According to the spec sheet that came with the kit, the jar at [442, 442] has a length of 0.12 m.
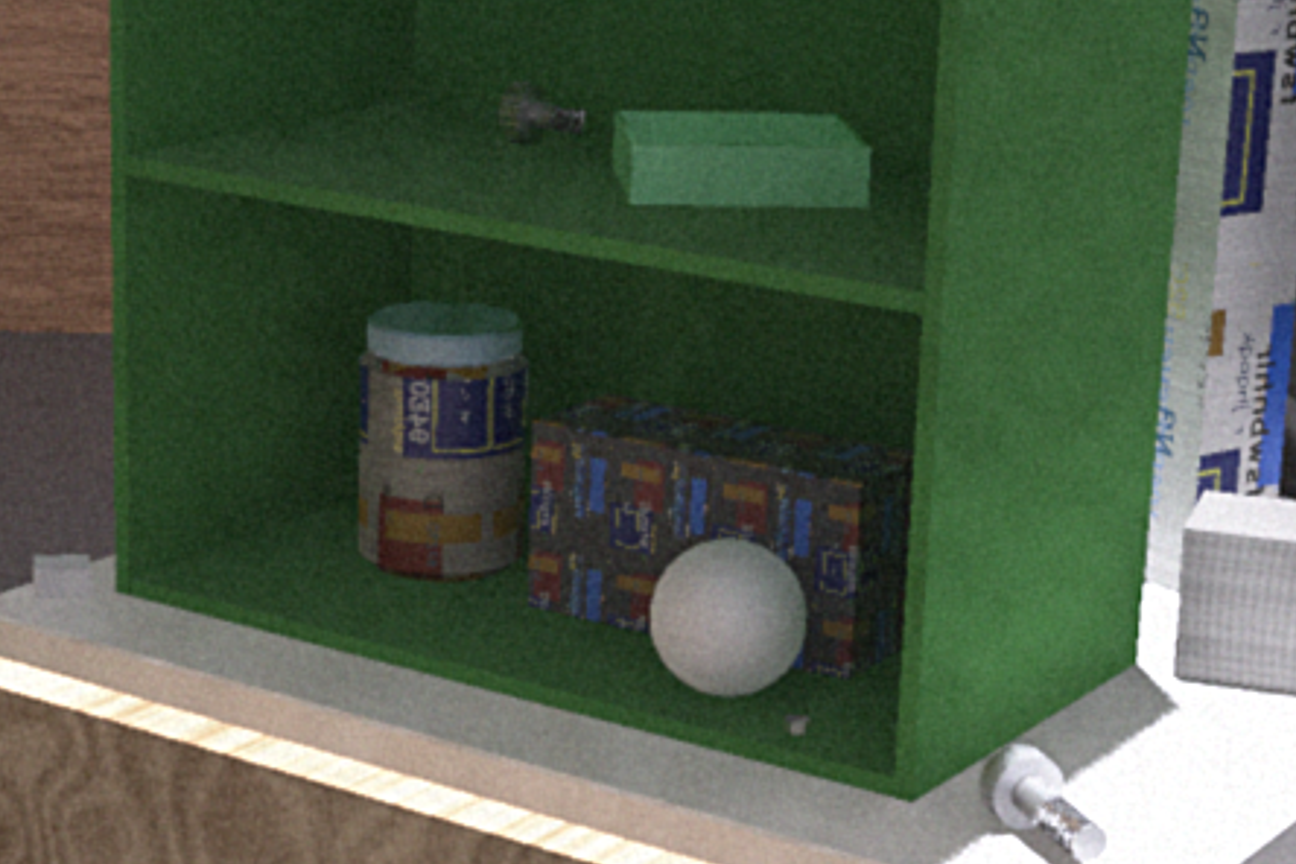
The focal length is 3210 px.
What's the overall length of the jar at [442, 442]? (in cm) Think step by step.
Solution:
Physical size = 12.0 cm, as given
Answer: 12.0 cm
